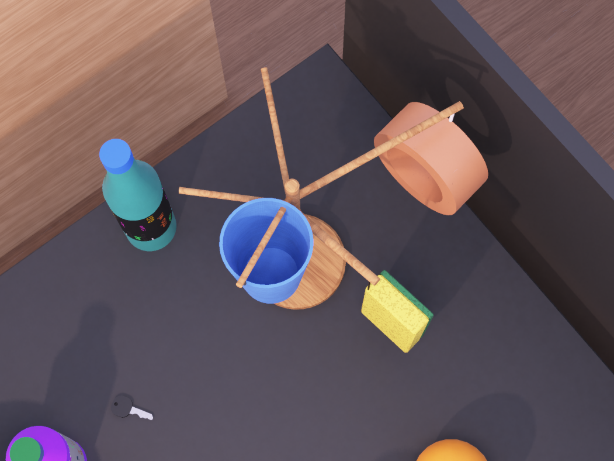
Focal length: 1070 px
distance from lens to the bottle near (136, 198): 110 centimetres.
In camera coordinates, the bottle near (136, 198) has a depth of 110 centimetres.
